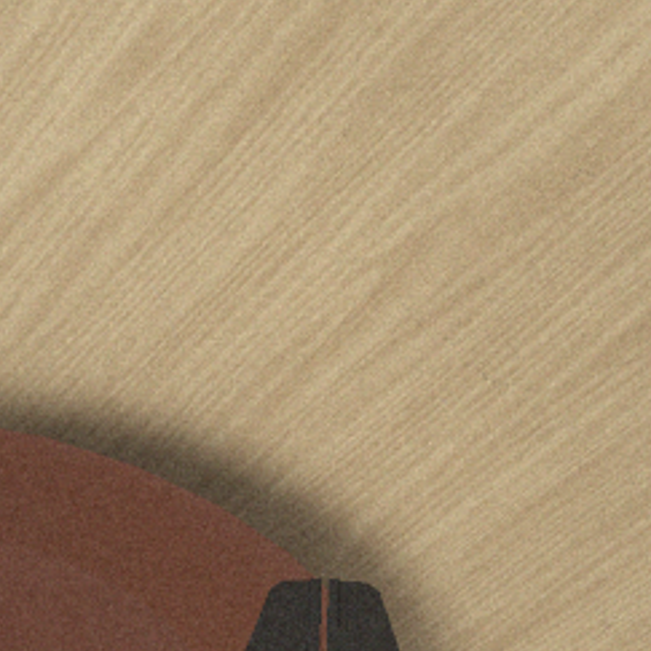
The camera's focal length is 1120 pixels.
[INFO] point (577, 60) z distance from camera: 23 cm
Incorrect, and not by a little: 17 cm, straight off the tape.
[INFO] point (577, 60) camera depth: 17 cm
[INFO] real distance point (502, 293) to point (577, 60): 4 cm
